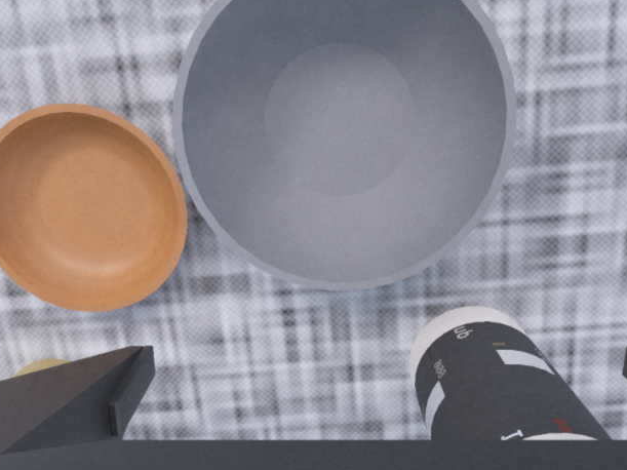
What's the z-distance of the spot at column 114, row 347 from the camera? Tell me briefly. The camera is 23.2 cm from the spot at column 114, row 347.
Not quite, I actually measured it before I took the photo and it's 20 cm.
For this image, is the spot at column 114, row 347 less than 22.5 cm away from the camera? Yes.
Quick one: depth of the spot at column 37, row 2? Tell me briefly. It's 16.7 cm away.
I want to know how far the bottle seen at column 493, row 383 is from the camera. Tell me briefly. It's 14.7 cm away.
